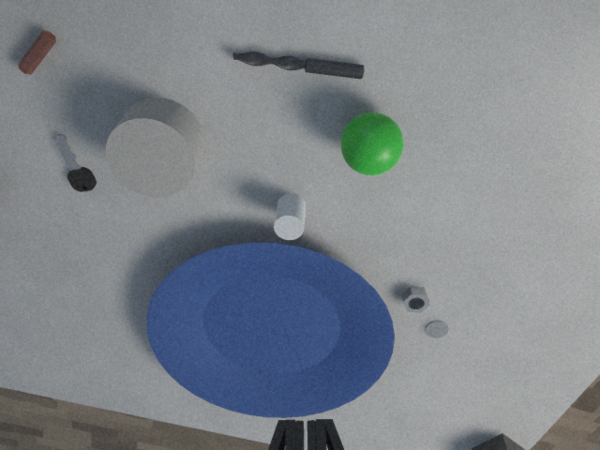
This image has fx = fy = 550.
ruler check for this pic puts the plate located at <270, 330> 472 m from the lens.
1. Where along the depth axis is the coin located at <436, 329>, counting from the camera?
464 mm
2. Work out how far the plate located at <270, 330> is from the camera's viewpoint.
I think there's been a mix-up: it looks like 472 mm, not 472 m.
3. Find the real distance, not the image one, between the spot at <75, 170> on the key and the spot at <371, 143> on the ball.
212 mm
